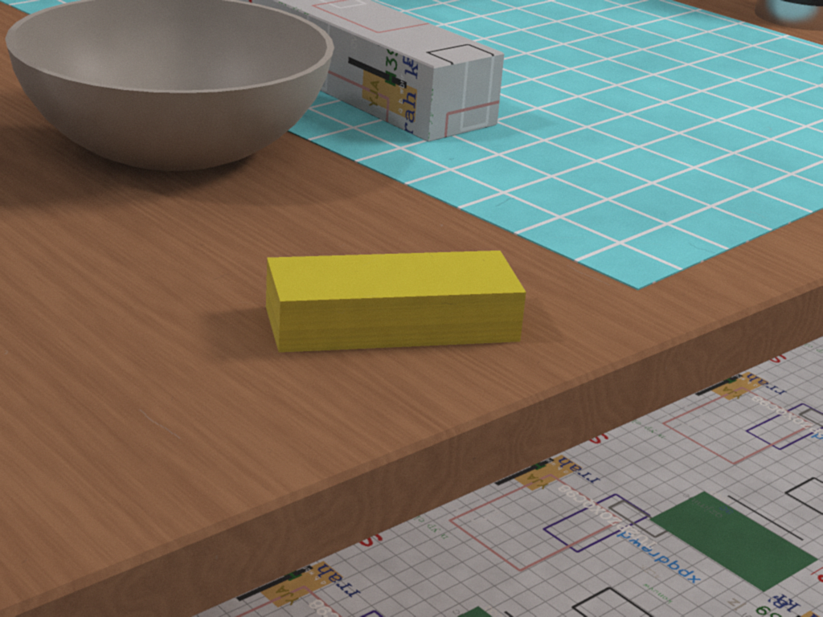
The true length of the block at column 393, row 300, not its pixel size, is 9 cm.
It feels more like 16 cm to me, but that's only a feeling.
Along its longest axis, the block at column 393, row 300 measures 9 cm.
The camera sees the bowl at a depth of 70.6 cm.
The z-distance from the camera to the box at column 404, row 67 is 68.9 cm.
